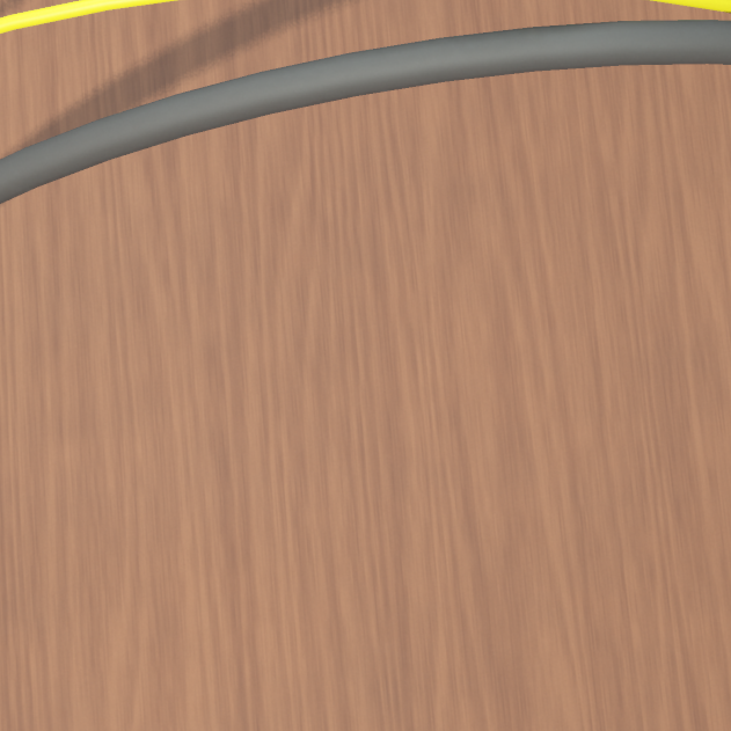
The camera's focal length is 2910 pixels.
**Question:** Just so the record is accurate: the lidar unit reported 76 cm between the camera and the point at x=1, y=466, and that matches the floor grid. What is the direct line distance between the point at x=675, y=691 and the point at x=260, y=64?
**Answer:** It comes to 20.1 cm.

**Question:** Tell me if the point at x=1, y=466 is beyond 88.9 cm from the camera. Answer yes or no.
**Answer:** No.

